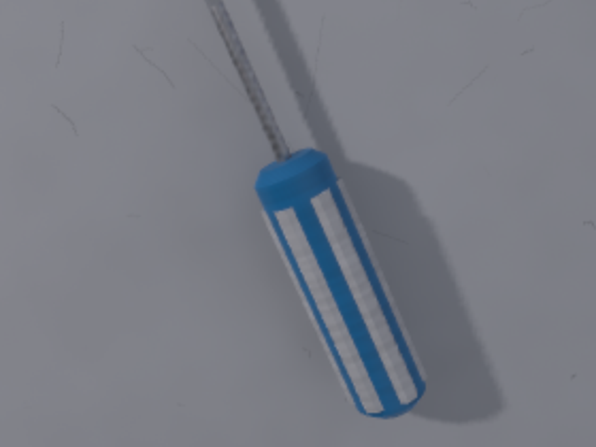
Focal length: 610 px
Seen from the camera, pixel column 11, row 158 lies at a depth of 16 cm.
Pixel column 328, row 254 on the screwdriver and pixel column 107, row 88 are 7 cm apart.
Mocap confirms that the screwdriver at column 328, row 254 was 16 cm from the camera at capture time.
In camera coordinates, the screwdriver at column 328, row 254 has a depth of 16 cm.
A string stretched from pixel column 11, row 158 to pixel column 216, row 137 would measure 6 cm.
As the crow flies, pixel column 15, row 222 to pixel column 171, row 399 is 7 cm.
